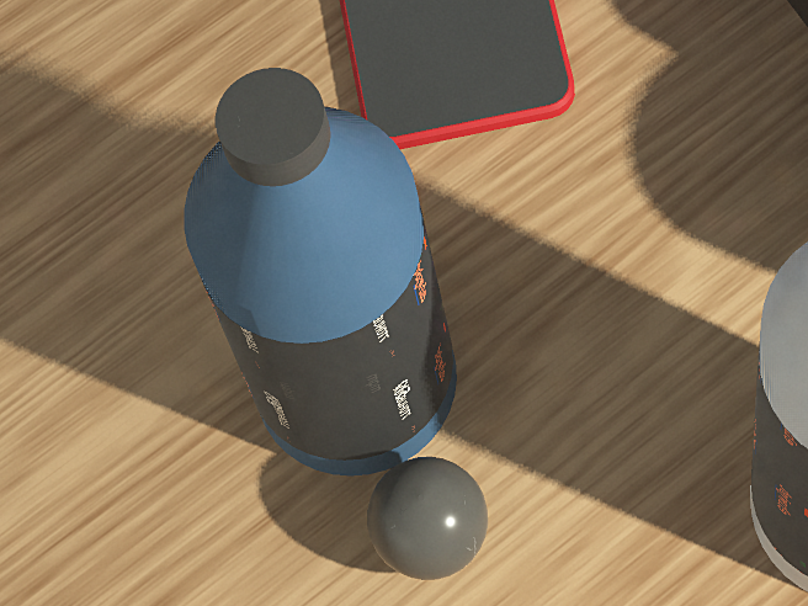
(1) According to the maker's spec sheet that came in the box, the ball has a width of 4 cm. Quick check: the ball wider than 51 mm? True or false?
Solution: false
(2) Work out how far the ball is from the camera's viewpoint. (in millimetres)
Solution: approximately 773 mm
